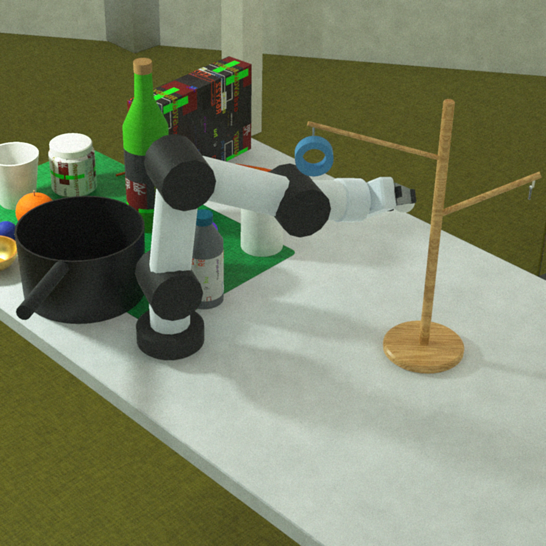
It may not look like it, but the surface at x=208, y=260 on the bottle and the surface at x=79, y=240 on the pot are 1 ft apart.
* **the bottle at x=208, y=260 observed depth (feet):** 6.9
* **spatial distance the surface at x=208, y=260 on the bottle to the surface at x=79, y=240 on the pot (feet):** 1
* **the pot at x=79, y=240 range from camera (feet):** 7.4
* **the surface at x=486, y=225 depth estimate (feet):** 14.5
